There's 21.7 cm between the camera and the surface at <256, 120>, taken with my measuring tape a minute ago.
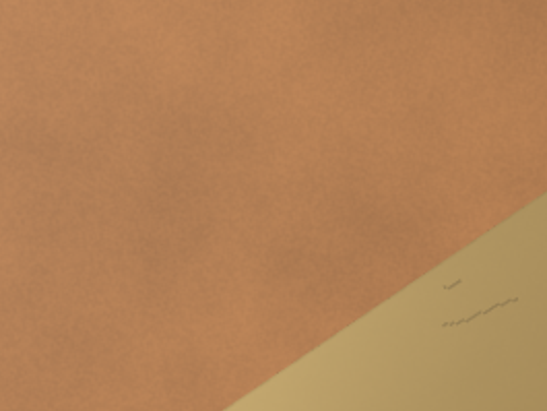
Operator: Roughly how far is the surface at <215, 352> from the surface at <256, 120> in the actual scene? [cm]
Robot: ~5 cm
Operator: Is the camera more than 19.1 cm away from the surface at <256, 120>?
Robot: Yes
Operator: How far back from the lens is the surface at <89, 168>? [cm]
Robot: ~21.6 cm
